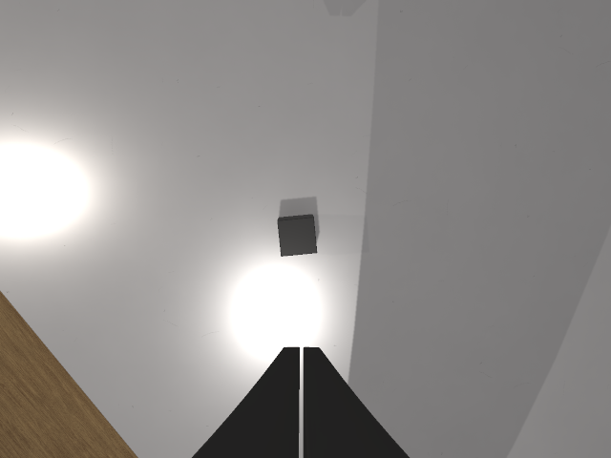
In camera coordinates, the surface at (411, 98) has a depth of 0.373 meters.
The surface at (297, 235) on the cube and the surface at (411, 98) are 0.173 meters apart.
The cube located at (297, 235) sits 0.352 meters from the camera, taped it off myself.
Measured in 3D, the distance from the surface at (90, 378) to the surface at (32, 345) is 1.229 meters.
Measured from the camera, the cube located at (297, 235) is 0.352 meters away.
